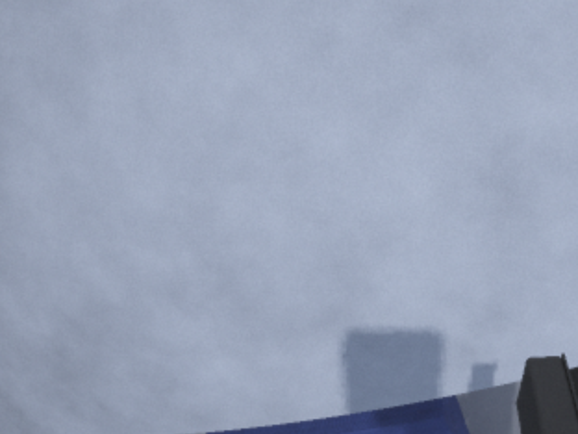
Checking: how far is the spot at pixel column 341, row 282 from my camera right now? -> 0.184 m.
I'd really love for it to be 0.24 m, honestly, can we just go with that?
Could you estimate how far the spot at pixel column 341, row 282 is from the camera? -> 0.184 m.
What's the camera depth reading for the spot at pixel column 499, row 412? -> 1.129 m.
